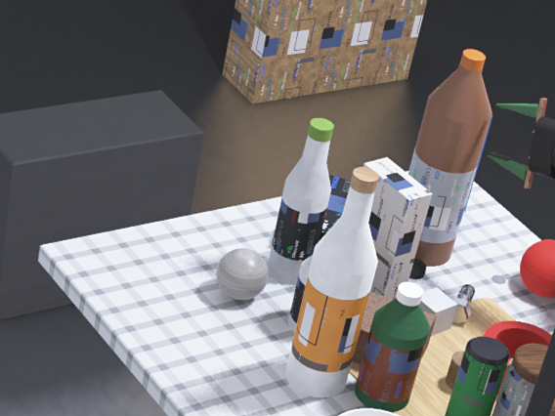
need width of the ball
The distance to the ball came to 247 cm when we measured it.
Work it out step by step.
Distance from the camera ≈ 247.0 cm (from the question)
Endpoints: (216, 273), (268, 273)
Apparent size = 268 − 216 = 52 px
Focal length ≈ 1700 px
Physical size = distance from the camera × apparent size ÷ focal length = 247.0 × 52 ÷ 1700 = 7.6 cm
